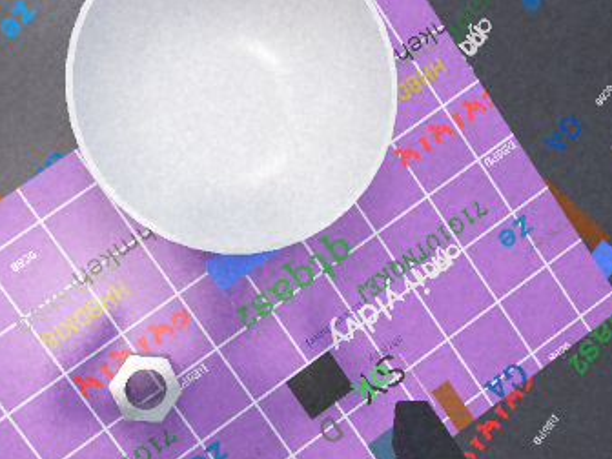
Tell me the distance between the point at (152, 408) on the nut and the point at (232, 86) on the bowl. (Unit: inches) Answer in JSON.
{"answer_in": 6.8}

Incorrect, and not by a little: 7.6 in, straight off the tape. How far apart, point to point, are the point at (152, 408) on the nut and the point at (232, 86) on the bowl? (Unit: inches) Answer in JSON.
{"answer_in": 7.6}

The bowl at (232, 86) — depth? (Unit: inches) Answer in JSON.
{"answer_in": 17.1}

